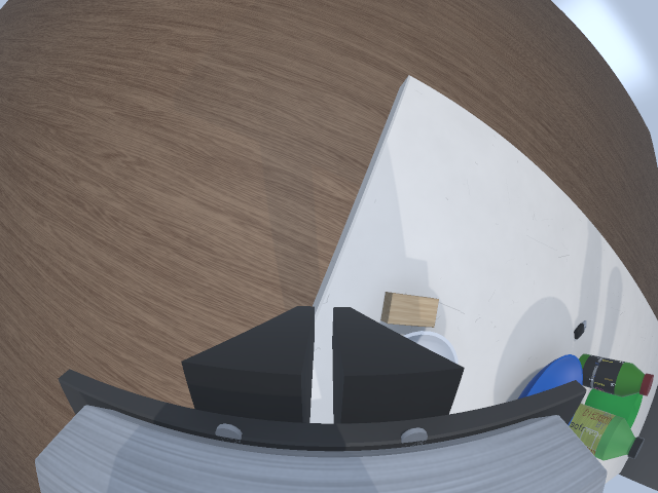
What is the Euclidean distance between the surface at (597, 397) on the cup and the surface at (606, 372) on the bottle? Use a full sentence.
The direct distance between the surface at (597, 397) on the cup and the surface at (606, 372) on the bottle works out to 122mm.
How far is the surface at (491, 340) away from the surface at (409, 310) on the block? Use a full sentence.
The segment joining the surface at (409, 310) on the block and the surface at (491, 340) has a length of 120mm.
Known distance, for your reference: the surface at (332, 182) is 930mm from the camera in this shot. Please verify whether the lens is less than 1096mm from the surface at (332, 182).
Yep.
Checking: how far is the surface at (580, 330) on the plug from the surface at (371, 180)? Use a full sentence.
The surface at (580, 330) on the plug and the surface at (371, 180) are 371mm apart.
